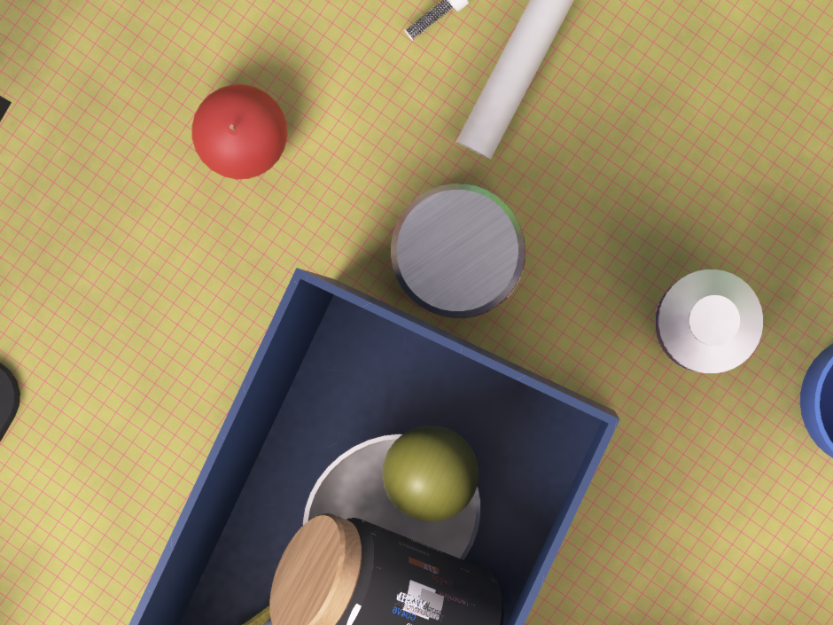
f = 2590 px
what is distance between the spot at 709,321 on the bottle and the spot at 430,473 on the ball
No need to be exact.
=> About 19 cm.
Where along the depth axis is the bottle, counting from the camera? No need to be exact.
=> About 153 cm.
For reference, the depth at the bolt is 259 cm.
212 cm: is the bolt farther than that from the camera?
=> Yes.
